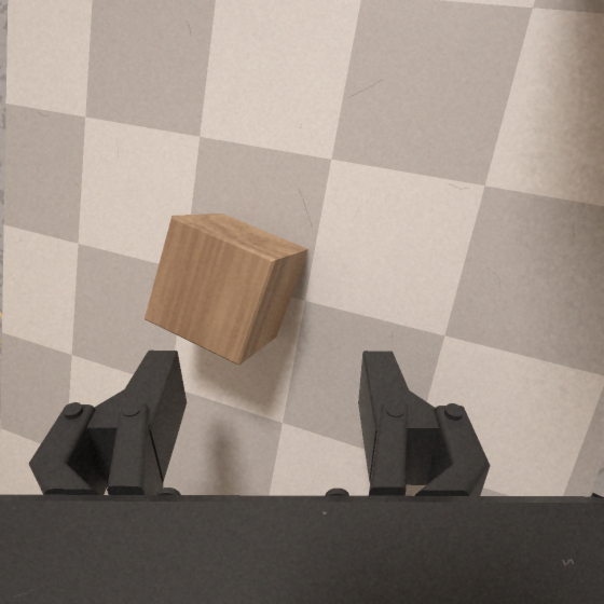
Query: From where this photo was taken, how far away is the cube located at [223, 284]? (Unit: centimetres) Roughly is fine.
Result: 15 centimeters
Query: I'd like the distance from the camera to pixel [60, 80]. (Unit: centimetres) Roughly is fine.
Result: 19 centimeters
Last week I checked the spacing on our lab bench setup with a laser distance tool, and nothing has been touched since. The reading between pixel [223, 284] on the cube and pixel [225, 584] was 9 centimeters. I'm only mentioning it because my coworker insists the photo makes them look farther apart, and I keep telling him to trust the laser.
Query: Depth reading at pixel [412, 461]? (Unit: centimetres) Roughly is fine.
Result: 13 centimeters
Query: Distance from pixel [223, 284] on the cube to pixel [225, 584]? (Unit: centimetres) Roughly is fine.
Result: 9 centimeters
